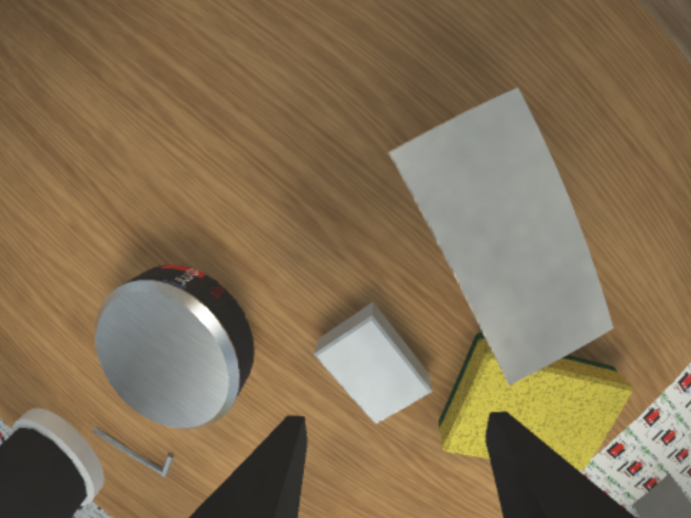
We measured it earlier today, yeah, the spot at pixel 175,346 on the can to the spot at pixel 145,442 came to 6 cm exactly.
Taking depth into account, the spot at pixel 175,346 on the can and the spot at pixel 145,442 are 6 cm apart.
